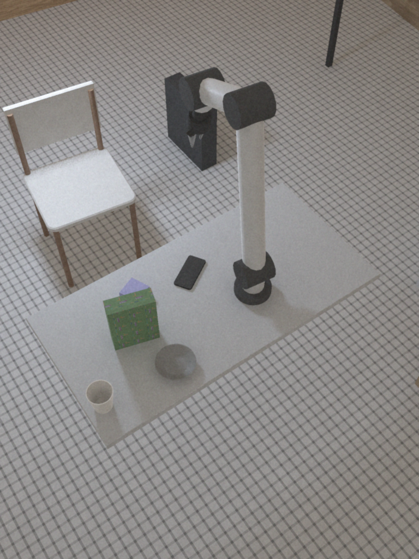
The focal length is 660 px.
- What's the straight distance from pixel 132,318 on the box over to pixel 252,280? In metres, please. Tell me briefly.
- Just about 0.4 metres.
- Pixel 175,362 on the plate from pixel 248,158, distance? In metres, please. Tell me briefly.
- Around 0.7 metres.
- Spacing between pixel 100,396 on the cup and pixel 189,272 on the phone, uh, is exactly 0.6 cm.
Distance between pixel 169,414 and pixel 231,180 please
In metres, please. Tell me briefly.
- Around 1.5 metres.
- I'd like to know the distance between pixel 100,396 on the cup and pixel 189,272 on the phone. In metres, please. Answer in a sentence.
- About 0.6 metres, going by the photo. Is 0.6 cm a typo?
